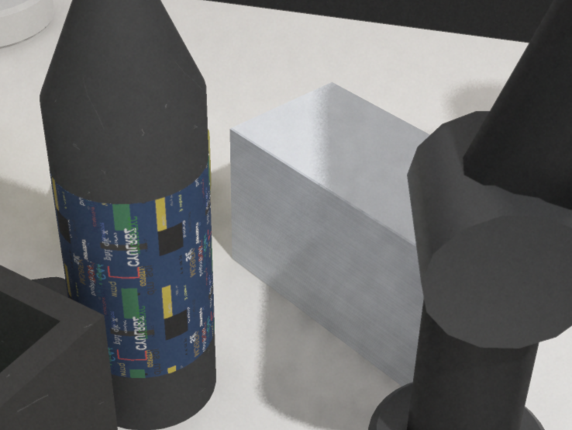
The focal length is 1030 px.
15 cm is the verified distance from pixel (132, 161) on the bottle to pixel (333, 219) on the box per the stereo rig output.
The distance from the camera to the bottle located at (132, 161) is 43.8 cm.
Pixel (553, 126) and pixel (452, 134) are 6.4 cm apart.
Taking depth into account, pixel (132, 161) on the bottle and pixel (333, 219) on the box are 15 cm apart.
